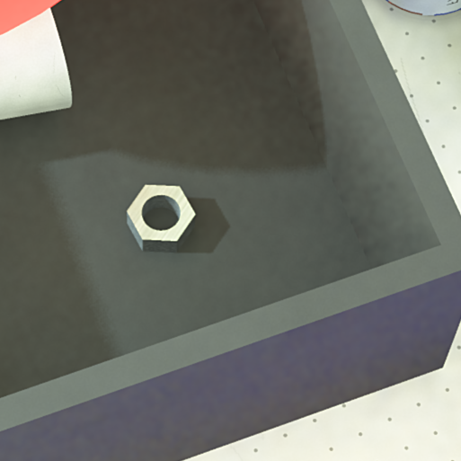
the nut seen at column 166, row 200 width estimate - 1 in
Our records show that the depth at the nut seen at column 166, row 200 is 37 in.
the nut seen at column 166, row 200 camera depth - 37 in
